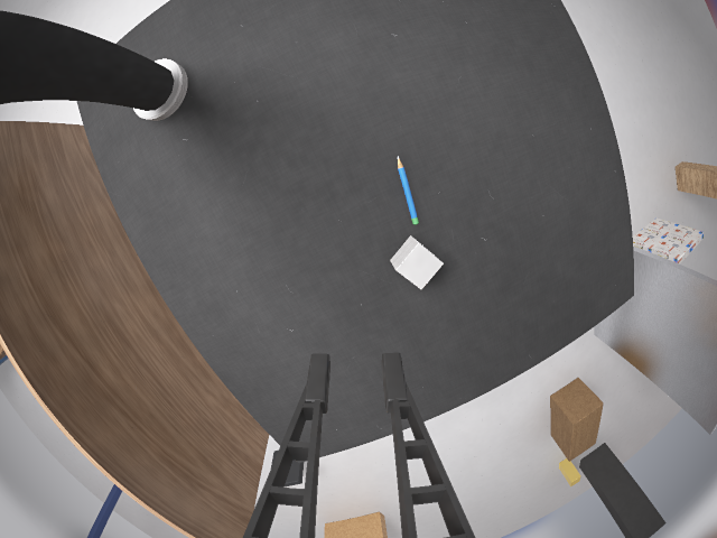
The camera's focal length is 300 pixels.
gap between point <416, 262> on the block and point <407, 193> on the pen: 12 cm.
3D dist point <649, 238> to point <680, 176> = 90.6 cm
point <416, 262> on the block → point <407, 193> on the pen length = 12 cm
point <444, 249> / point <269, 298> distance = 34.2 cm
